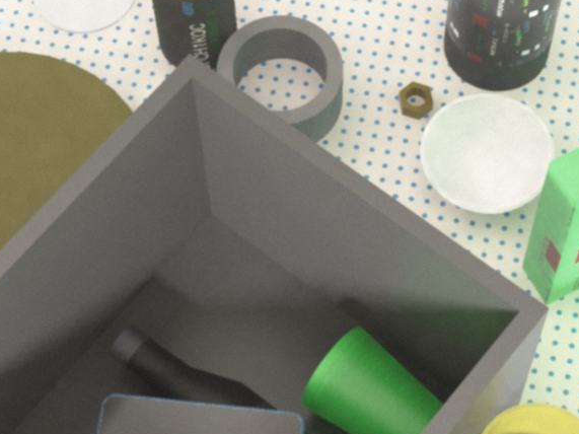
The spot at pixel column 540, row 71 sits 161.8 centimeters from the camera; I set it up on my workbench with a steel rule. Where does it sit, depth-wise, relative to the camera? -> 161.8 centimeters
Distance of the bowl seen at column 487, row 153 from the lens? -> 157.9 centimeters
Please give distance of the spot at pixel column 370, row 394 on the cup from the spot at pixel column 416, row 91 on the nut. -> 34.1 centimeters
